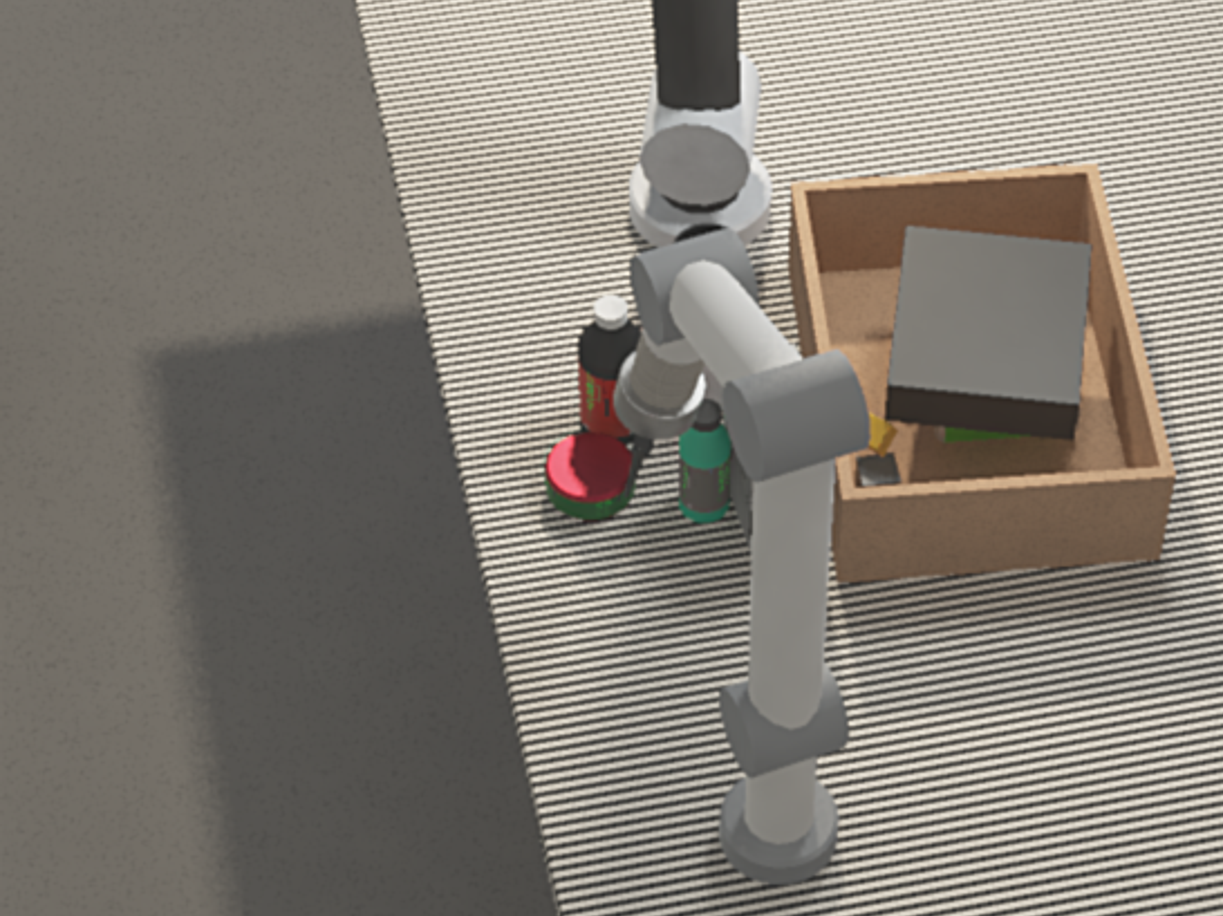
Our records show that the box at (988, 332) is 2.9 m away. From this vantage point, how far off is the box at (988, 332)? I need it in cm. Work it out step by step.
Depth ≈ 290.0 cm (from the question)
Answer: 290.0 cm
